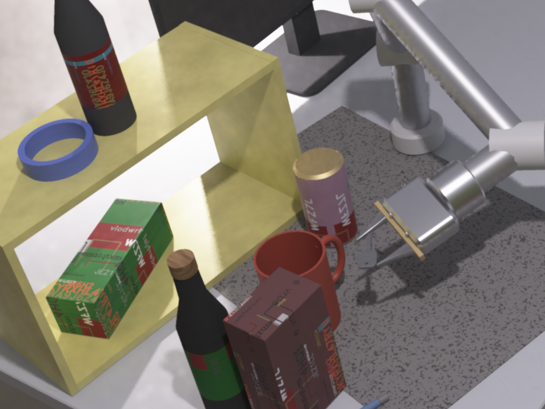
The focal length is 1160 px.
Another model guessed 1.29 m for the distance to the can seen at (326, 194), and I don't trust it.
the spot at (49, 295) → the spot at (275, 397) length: 0.36 m.
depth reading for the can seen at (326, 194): 1.47 m.
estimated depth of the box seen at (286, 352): 1.23 m.
